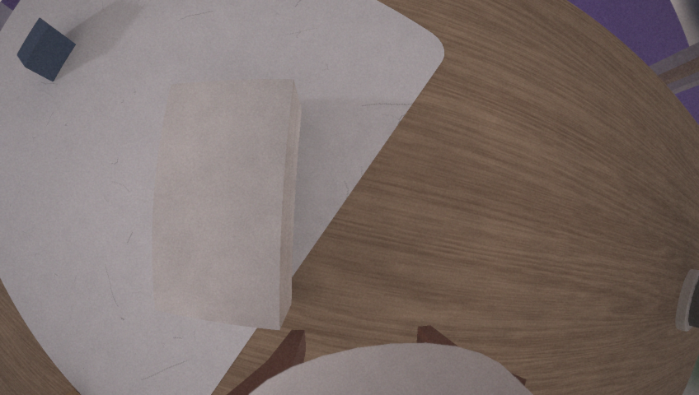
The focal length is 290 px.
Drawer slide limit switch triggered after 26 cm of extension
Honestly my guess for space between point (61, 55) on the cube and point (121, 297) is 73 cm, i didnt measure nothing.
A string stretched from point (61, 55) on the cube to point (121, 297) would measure 23 cm.
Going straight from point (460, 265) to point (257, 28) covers 20 cm.
